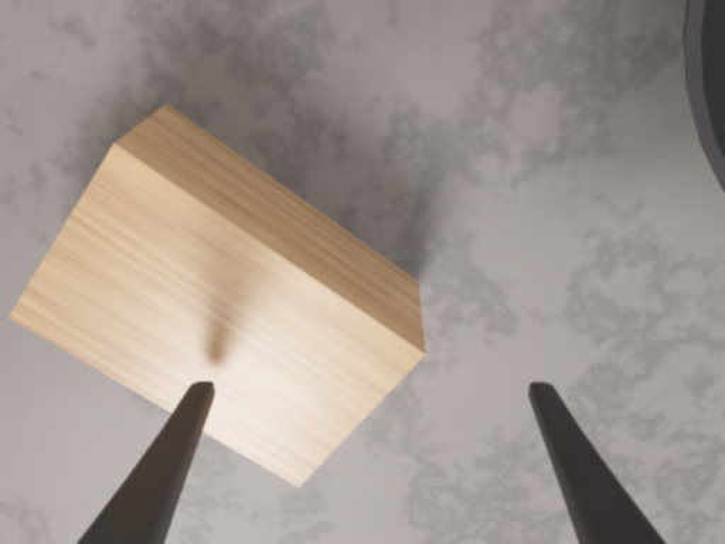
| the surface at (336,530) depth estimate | 9.3 in |
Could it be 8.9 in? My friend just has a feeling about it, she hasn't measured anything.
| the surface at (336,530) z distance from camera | 9.3 in |
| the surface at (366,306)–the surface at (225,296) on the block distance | 1.3 in |
